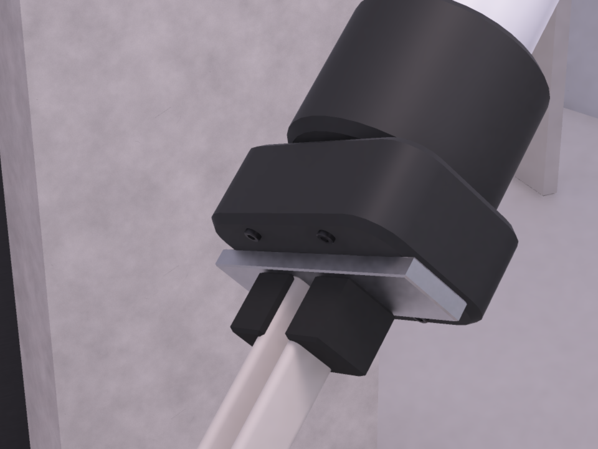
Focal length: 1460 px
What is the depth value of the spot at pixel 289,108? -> 181.6 cm
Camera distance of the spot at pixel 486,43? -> 40 cm
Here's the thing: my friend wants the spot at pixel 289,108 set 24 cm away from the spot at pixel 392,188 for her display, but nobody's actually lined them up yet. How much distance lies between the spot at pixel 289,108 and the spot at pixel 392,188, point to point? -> 145.3 cm
